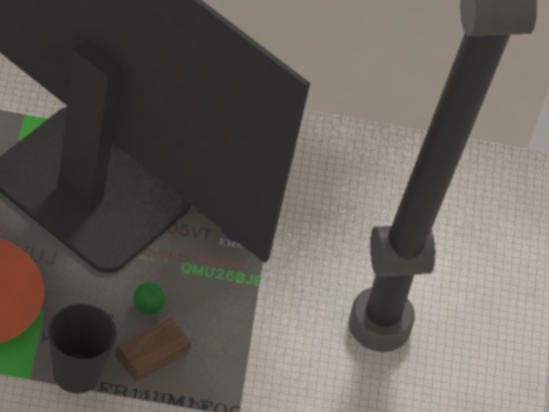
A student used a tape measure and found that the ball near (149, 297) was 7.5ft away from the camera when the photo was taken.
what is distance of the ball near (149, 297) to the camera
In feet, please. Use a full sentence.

The z-distance from the camera to the ball near (149, 297) is 7.5ft.

